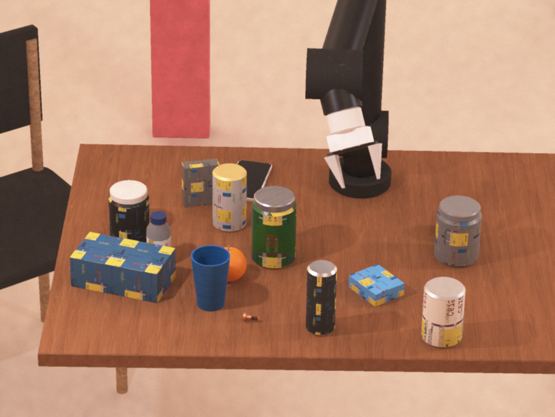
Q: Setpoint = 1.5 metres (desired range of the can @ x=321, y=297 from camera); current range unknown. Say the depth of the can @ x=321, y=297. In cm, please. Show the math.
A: Actual span ≈ 5.2 cm
Endpoints: (307, 297), (335, 298)
Span in pixels = √((335 − 307)² + (298 − 297)²) = 28 px
Focal length ≈ 1960 px
Depth = focal length × actual span ÷ span in pixels = 1960 × 5.2 ÷ 28 = 364.0 cm
